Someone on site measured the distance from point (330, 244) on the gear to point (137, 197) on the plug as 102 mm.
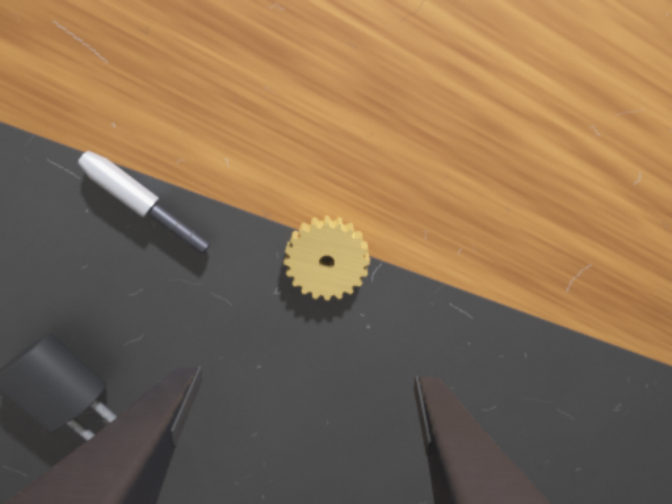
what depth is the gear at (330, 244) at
about 251 mm
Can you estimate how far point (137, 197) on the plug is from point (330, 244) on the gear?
102 mm
